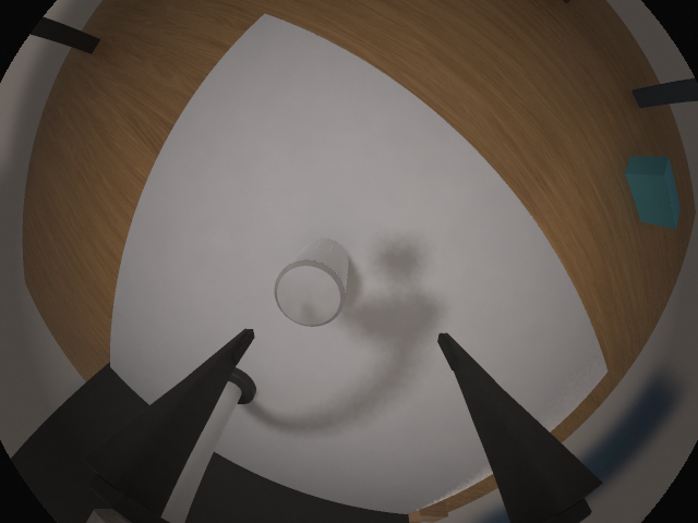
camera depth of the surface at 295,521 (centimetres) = 42.3
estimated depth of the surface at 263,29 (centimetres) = 23.8
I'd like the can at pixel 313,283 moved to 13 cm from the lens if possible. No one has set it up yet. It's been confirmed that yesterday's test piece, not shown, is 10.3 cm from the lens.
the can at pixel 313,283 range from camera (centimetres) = 21.1
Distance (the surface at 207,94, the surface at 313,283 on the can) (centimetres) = 33.8
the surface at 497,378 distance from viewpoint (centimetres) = 38.6
